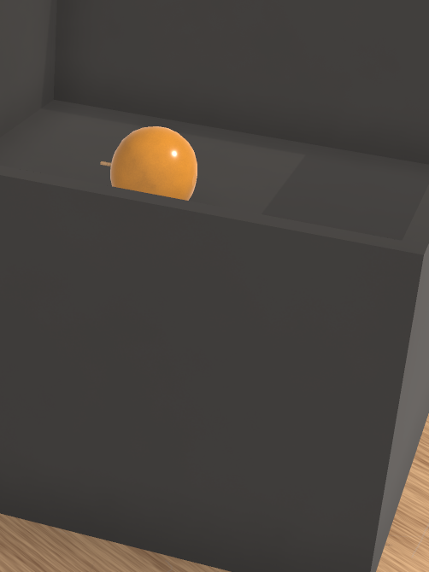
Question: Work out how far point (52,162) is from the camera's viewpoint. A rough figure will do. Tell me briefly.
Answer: In camera coordinates, point (52,162) has a depth of 109 cm.

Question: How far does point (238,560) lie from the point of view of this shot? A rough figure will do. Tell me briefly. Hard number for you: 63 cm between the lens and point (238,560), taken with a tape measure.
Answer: The scene depth at point (238,560) is 63 cm.

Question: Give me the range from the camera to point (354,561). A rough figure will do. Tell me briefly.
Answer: The distance between the lens and point (354,561) is 61 cm.

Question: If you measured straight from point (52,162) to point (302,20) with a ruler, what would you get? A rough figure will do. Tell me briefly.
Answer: Between point (52,162) and point (302,20), the distance is 23 cm.

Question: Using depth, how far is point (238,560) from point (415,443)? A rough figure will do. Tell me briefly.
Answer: Between point (238,560) and point (415,443), the distance is 14 cm.

